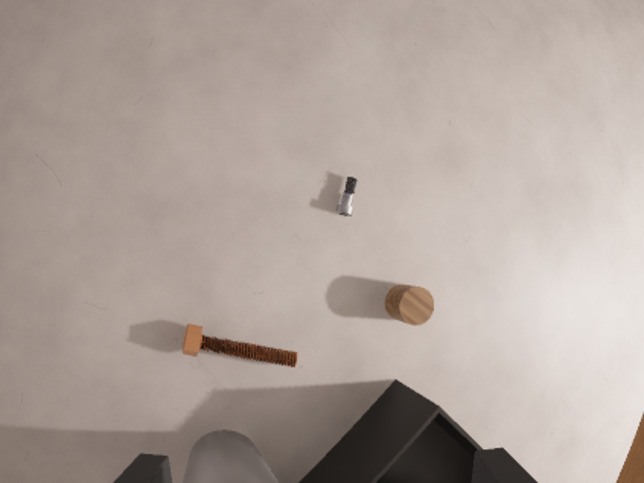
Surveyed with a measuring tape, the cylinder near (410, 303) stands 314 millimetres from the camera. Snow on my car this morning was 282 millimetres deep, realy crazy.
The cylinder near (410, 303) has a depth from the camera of 314 millimetres.
